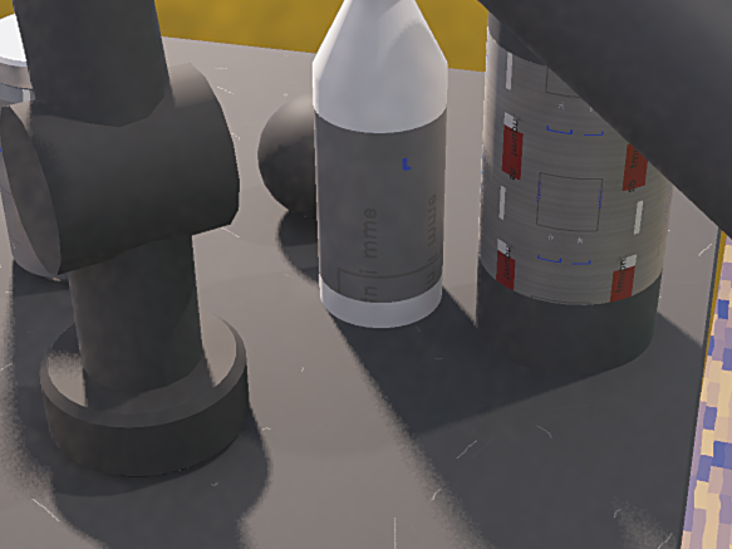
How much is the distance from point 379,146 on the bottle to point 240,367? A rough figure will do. 12 cm
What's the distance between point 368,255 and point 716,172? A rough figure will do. 29 cm
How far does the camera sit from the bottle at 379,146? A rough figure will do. 64 cm
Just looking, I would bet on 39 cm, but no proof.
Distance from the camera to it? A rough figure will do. 64 cm
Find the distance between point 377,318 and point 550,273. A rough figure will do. 10 cm
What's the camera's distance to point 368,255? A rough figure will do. 67 cm
